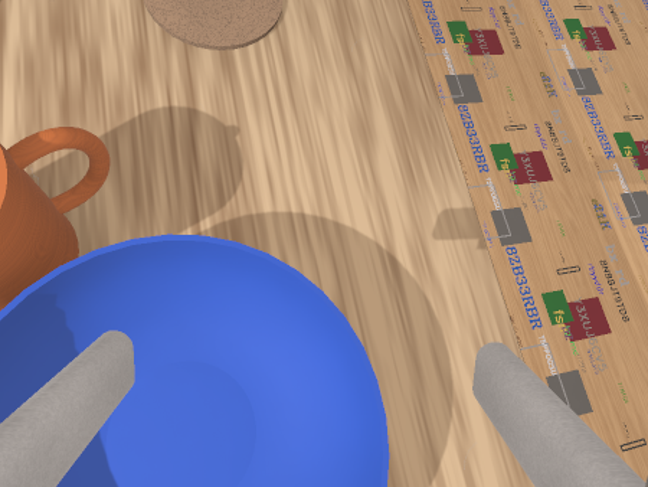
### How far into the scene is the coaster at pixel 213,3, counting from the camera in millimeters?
322 mm

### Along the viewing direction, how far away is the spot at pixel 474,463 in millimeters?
265 mm

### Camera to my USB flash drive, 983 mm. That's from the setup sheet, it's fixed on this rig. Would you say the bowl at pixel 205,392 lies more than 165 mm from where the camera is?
yes

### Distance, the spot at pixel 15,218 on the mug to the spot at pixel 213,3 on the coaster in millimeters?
226 mm

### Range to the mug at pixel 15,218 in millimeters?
174 mm

